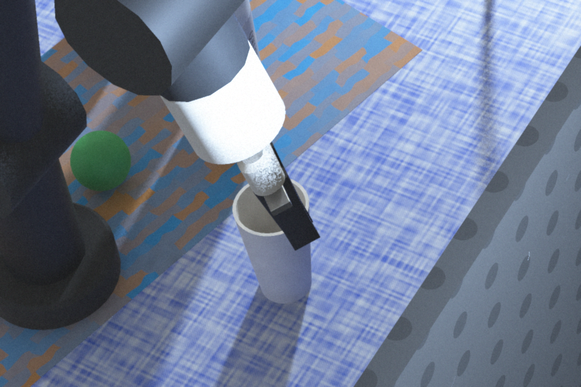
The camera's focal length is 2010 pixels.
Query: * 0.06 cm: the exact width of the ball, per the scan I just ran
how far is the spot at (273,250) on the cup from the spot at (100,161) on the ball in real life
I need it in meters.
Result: 0.23 m
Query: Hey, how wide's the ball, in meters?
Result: That 0.06 cm doesn't fit this picture. I'd estimate 0.06 m.
